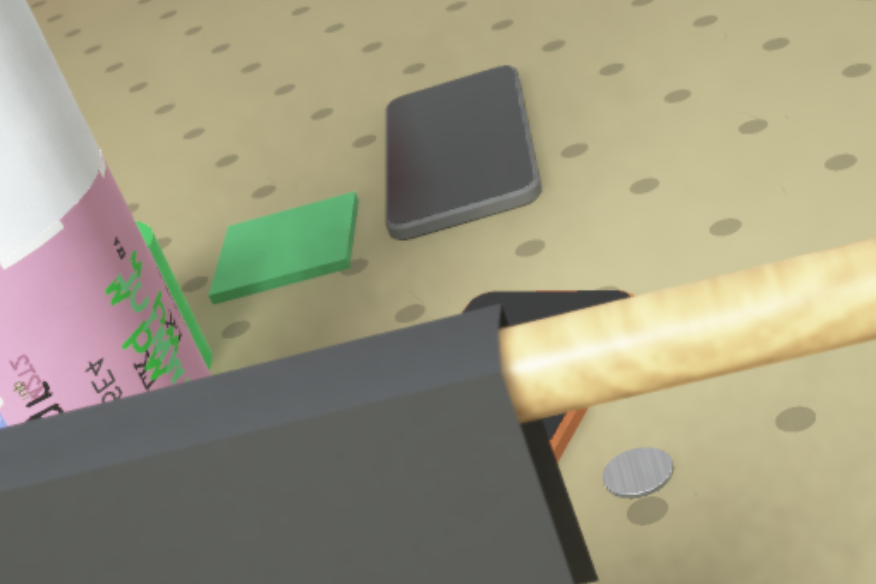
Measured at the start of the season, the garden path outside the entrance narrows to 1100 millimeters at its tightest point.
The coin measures 22 millimeters across.
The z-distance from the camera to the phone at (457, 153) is 659 millimeters.
